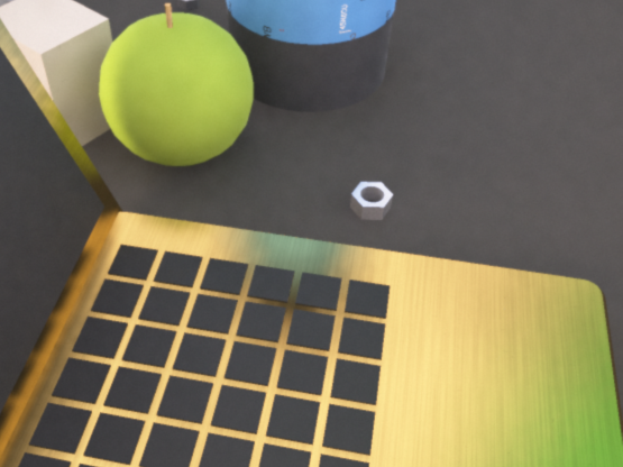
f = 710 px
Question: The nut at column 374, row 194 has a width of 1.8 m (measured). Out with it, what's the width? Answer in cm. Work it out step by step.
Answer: 1.8 m can't be right, so I'll go by the picture.
Distance ≈ 31.9 cm
Edges: (350, 200), (391, 200)
Span in the image = 391 - 350 = 41 px
True span = distance · span in the image / focal length = 31.9 · 41 / 710 = 1.8 cm
